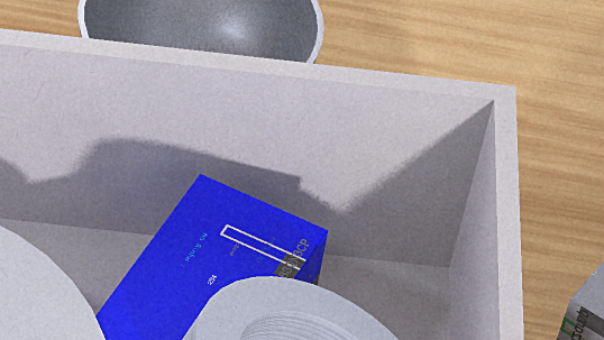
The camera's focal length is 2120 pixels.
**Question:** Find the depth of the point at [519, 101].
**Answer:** Relative to the camera, the point at [519, 101] sits at a depth of 111.6 cm.

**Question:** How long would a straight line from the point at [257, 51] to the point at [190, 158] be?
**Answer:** The 3D distance between the point at [257, 51] and the point at [190, 158] comes to 13.9 cm.

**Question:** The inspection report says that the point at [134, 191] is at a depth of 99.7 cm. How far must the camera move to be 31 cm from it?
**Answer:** That would be 68.7 cm.

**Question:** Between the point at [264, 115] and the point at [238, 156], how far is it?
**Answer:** The Euclidean distance from the point at [238, 156] to the point at [264, 115] measures 3 cm.

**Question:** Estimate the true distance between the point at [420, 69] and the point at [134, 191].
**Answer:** Taking depth into account, the point at [420, 69] and the point at [134, 191] are 20 cm apart.

